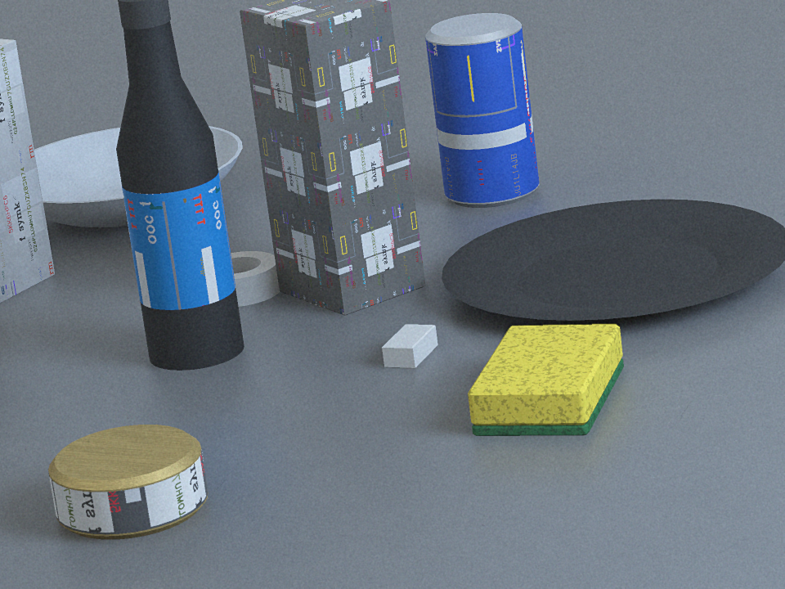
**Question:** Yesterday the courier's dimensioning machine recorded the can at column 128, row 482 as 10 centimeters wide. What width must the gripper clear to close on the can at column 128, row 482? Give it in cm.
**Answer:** 10 centimeters.

